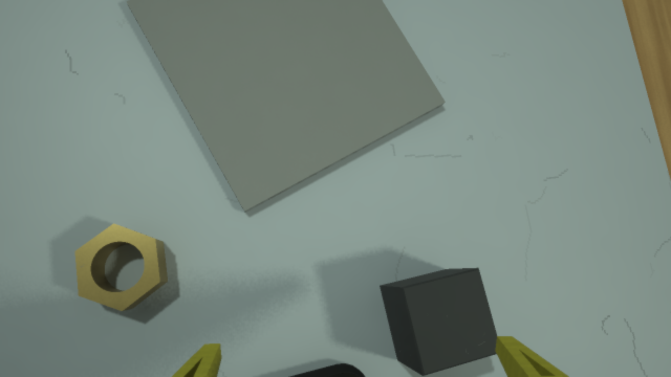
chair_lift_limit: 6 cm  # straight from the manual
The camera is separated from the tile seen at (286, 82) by 18 cm.
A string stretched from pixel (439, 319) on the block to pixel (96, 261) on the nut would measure 12 cm.
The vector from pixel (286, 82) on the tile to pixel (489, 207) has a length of 10 cm.
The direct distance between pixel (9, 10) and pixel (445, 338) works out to 20 cm.
